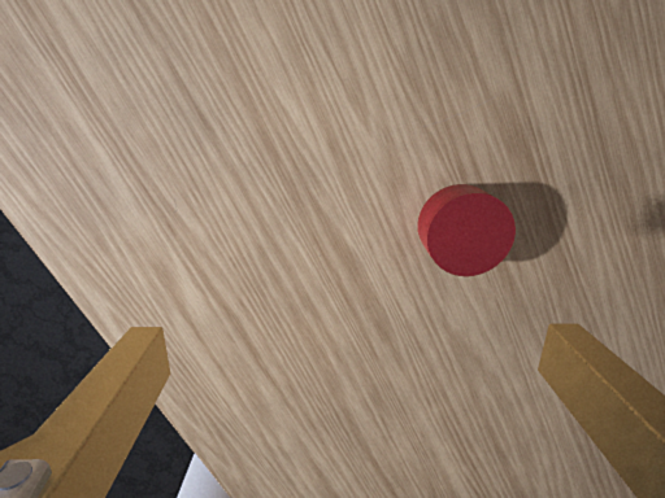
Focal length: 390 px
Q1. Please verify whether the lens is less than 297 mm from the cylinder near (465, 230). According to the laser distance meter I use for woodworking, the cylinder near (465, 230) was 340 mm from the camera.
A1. No.

